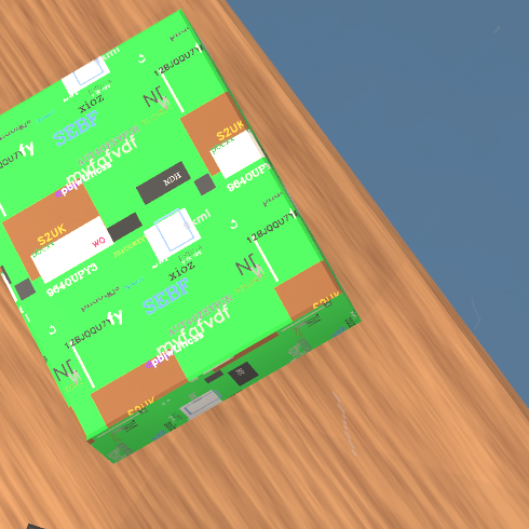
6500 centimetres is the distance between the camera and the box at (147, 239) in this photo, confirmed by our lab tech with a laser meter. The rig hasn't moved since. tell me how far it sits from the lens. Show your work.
6500 centimetres can't be right, so I'll go by the picture.
Real size ≈ 7.4 cm
Endpoints: (19, 309), (272, 164)
Size in the image = √((272 - 19)² + (309 - 164)²) = 292 px
Focal length ≈ 2790 px
Distance = focal length · real size / size in the image = 2790 · 7.4 / 292 = 70.7 cm
